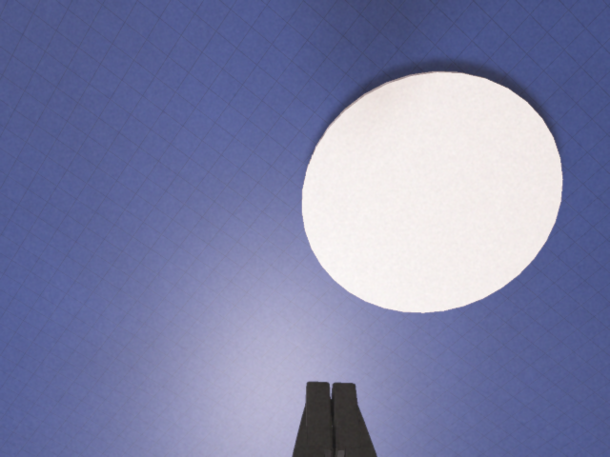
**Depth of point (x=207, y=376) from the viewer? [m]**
0.232 m.

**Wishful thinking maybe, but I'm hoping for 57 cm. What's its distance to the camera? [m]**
0.232 m.

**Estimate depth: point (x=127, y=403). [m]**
0.241 m.

